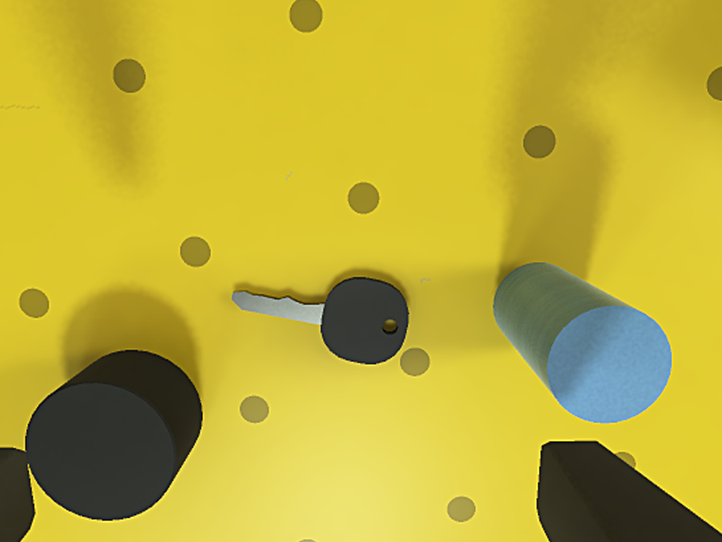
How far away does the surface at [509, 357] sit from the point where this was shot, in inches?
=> Around 5.8 inches.
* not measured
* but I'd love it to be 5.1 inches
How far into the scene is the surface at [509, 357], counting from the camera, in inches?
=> I'd say 5.8 inches.
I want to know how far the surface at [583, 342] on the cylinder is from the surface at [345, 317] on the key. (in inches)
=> They're about 2.4 inches apart.
